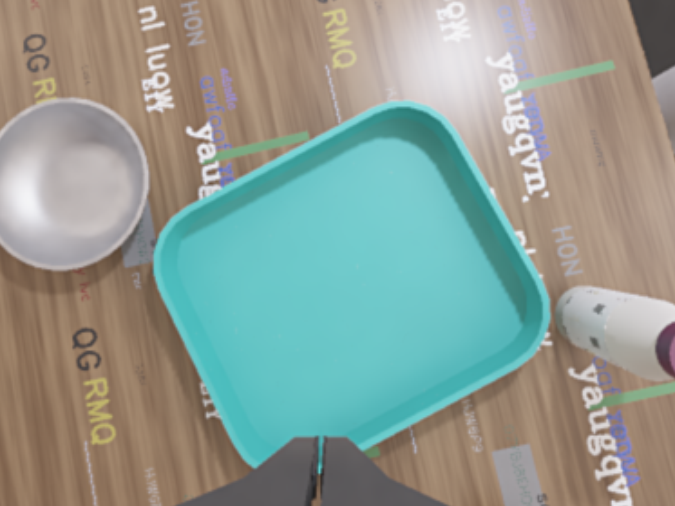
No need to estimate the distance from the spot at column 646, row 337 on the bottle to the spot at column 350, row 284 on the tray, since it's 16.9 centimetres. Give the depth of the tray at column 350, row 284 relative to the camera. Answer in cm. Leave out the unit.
36
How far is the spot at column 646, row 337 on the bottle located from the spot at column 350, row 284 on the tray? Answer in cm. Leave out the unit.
16.9
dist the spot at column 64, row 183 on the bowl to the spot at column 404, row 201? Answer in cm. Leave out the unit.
22.8
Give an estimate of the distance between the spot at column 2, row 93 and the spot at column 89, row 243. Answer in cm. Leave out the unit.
12.7
